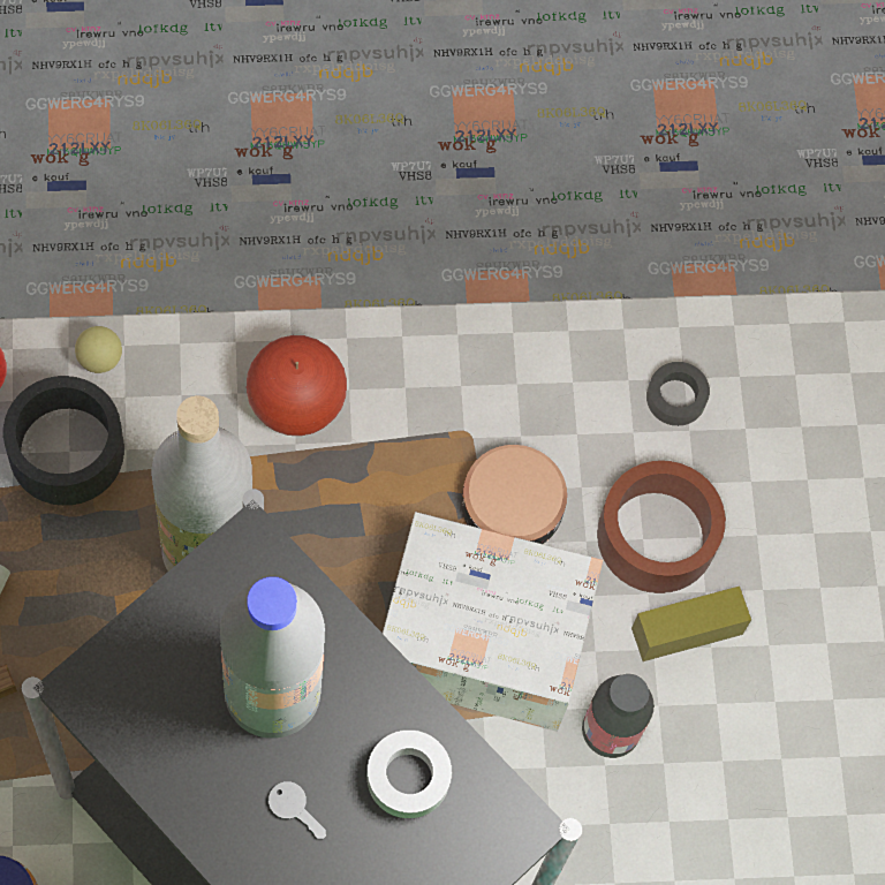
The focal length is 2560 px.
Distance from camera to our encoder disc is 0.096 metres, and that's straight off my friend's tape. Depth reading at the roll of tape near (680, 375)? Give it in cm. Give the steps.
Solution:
Physical size ≈ 5.0 cm
Edges: (650, 380), (704, 407)
Size in pixels = √((704 − 650)² + (407 − 380)²) = 60 px
Depth = focal length × physical size ÷ size in pixels = 2560 × 5.0 ÷ 60 = 213.3 cm
